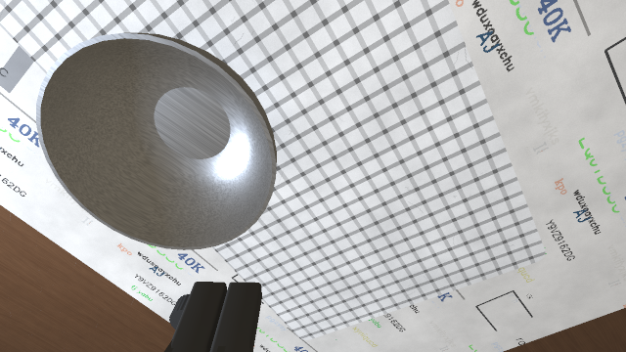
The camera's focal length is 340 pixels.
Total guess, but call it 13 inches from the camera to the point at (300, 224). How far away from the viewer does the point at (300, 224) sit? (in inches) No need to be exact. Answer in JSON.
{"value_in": 14}
